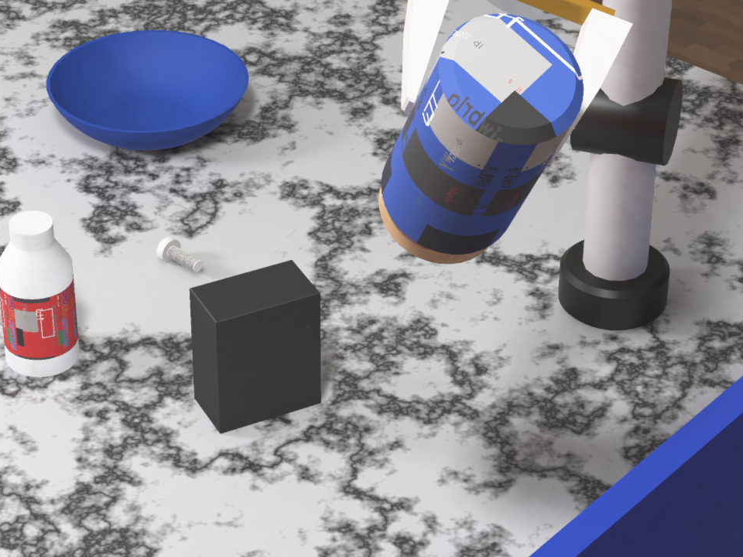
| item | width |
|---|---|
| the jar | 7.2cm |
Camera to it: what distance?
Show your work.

True size ≈ 7.2 cm (given)
Endpoints: (412, 107), (542, 172)
Size in pixels = √((542 − 412)² + (172 − 107)²) = 145 px
Focal length ≈ 2430 px
Distance = focal length × true size / size in pixels = 2430 × 7.2 / 145 = 120.7 cm
